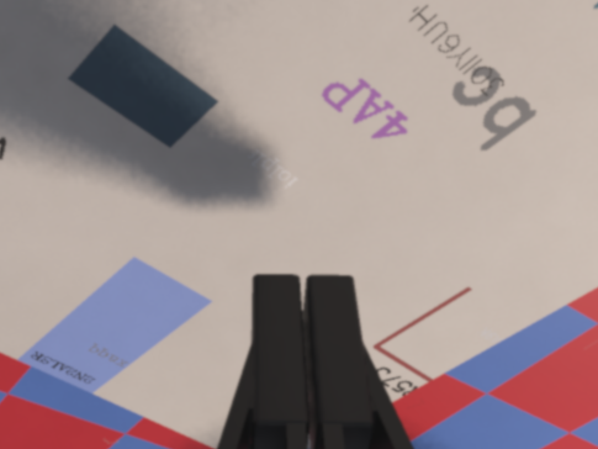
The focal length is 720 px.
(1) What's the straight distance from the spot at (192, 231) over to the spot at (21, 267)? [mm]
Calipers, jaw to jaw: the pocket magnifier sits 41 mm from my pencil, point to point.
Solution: About 38 mm.
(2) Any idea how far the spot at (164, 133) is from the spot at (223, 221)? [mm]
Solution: About 25 mm.
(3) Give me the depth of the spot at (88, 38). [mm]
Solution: About 115 mm.
